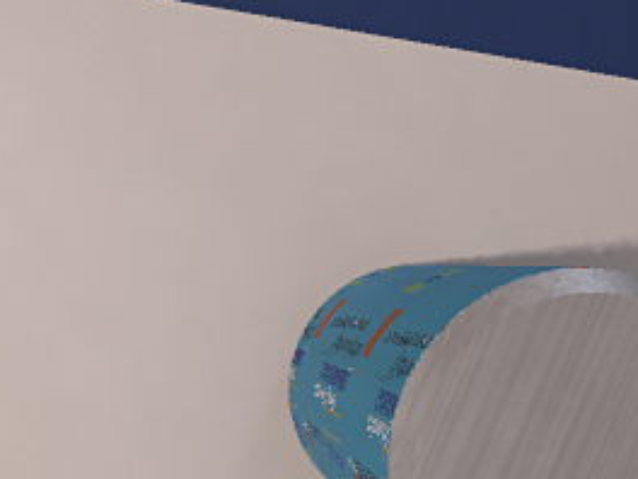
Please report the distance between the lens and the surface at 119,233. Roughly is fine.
~0.31 m
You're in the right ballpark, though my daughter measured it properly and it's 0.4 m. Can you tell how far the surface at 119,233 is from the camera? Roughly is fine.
0.4 m
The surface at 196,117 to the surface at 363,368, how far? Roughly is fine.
~0.14 m
